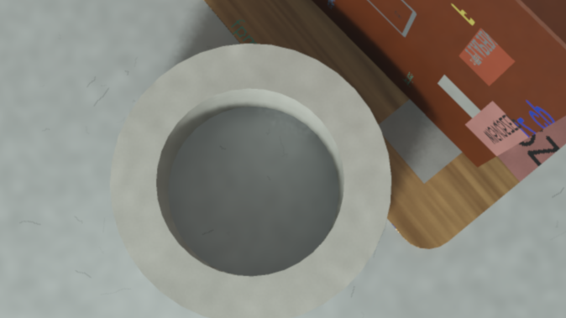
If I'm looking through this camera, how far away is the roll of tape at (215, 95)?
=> I'd say 0.462 m.
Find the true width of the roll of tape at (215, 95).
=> My estimate is 0.113 m.
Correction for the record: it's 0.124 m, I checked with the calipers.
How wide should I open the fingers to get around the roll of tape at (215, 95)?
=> 0.124 m wide.
